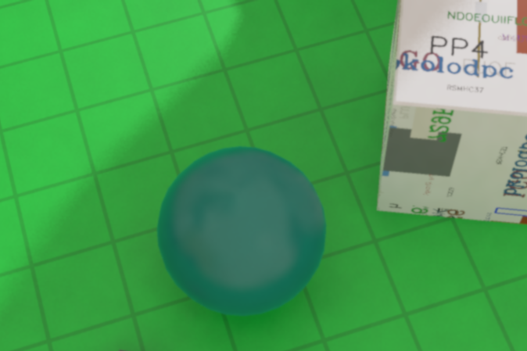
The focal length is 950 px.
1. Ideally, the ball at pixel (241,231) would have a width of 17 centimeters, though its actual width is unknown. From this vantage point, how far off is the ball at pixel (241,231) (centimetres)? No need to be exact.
29
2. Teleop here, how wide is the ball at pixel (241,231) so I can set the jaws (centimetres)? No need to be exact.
5
